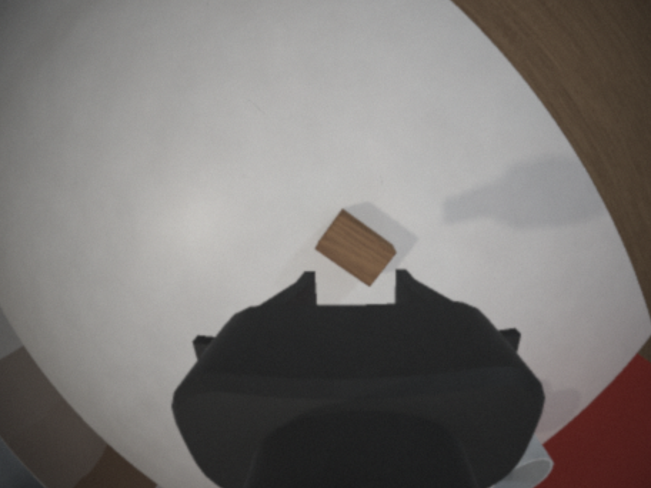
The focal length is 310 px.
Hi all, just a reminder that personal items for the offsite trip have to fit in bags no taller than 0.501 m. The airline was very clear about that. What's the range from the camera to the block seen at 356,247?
0.268 m.
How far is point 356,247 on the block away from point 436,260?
0.091 m.
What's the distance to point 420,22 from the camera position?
0.245 m.
